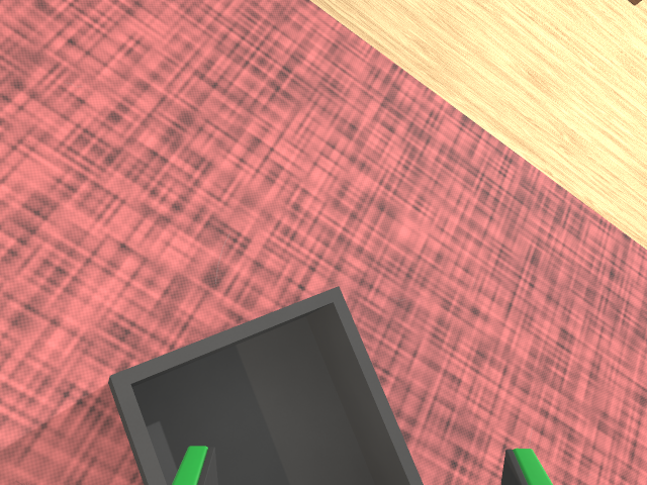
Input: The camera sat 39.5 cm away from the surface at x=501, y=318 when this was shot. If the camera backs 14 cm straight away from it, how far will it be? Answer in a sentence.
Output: That would be 53.5 cm.
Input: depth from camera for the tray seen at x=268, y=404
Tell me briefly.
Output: 31.3 cm from the camera.
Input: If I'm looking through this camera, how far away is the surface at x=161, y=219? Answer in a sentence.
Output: That's 32.6 cm.
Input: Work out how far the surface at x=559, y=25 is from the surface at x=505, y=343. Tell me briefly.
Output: Straight line: 226.2 cm.
